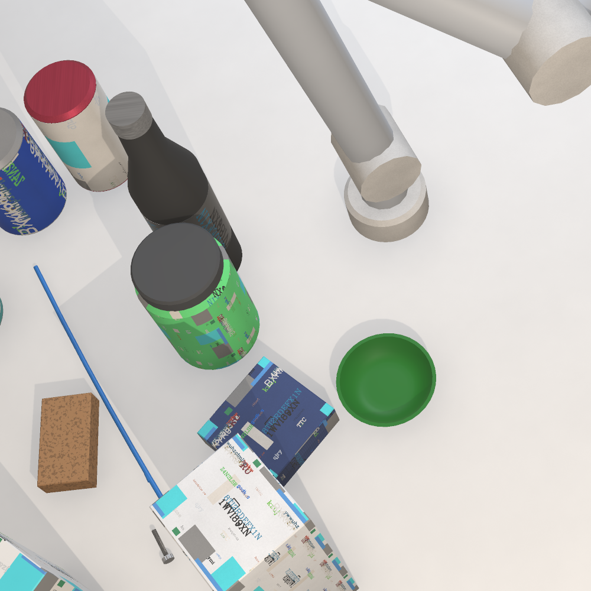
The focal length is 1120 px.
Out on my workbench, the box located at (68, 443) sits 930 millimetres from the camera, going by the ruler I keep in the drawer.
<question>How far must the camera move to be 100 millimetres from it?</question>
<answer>830 millimetres.</answer>
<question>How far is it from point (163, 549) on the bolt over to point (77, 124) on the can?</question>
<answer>366 millimetres.</answer>
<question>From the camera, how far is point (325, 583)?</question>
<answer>786 millimetres.</answer>
